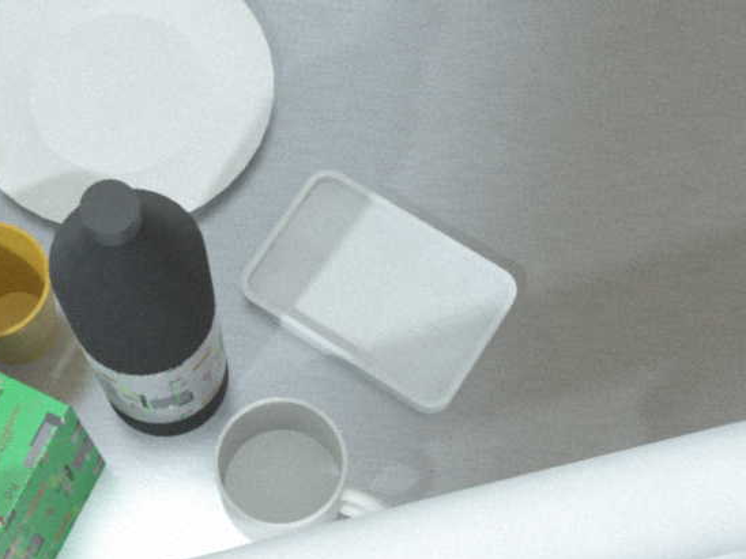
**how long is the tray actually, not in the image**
~17.3 centimeters

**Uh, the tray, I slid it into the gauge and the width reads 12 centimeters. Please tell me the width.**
12 centimeters

